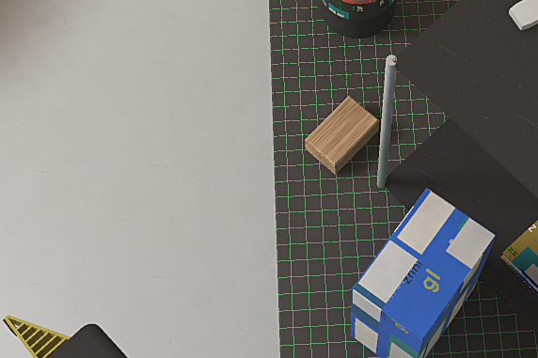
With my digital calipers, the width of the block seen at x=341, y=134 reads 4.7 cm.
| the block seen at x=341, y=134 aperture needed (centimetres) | 4.7 |
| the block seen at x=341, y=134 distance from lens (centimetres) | 115.8 |
